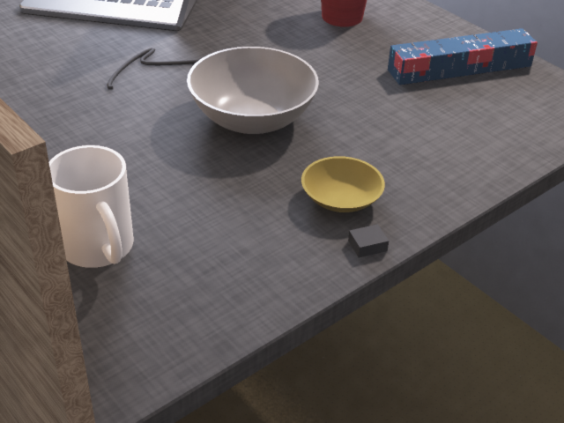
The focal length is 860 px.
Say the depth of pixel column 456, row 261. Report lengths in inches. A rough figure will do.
Approx. 74 inches
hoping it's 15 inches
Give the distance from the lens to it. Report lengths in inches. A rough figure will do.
Approx. 74 inches
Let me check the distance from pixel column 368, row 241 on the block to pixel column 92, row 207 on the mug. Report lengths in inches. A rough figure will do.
Approx. 11 inches
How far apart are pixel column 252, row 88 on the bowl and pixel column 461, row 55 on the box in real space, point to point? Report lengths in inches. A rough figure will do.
Approx. 11 inches
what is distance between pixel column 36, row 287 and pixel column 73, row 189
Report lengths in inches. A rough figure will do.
Approx. 13 inches
